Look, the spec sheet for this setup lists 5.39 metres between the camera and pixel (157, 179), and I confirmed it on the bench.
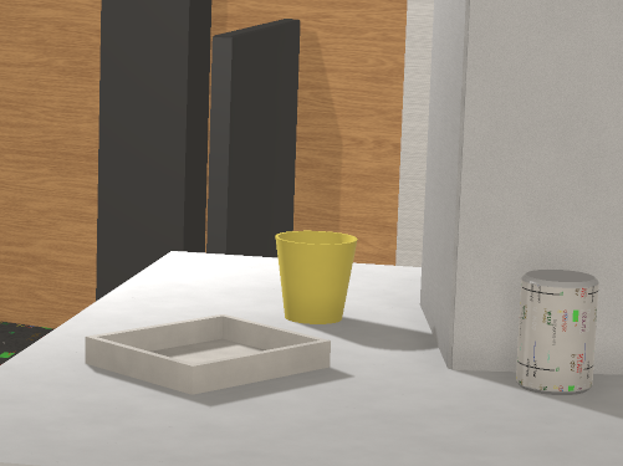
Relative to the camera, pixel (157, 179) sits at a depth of 5.39 metres.
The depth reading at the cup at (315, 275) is 2.35 metres.
